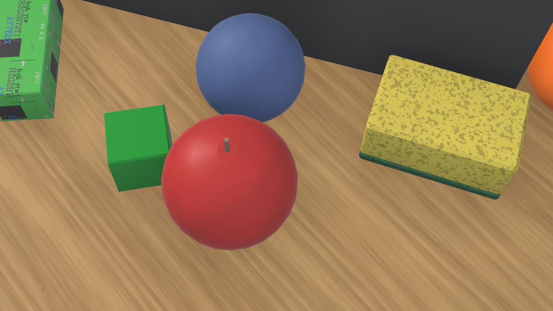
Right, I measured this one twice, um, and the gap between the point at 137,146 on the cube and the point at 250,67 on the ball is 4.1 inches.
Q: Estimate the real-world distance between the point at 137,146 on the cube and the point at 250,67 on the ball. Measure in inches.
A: 4.1 inches
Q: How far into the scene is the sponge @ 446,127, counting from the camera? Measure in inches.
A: 20.3 inches.
